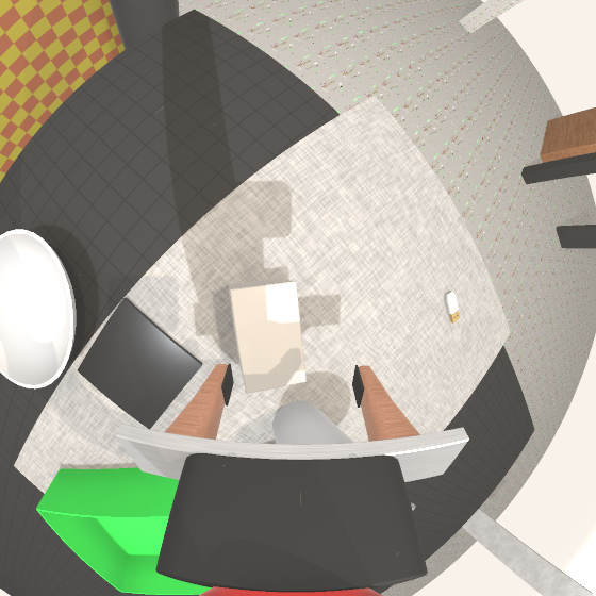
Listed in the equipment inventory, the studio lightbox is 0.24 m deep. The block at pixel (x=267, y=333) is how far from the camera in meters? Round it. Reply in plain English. About 0.16 m from the camera.
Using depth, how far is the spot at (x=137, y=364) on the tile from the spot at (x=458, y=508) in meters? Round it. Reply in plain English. ~0.62 m
